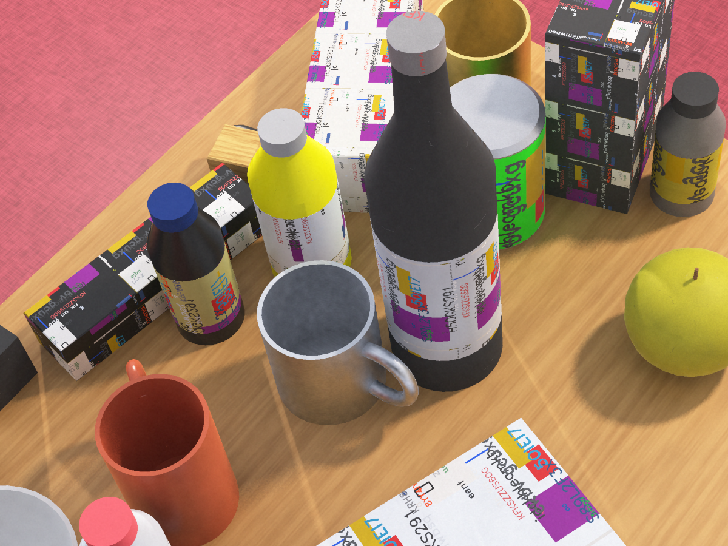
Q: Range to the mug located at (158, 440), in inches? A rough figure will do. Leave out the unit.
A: 36
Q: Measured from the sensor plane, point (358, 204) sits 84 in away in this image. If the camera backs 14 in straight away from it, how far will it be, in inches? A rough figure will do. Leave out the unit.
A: 98
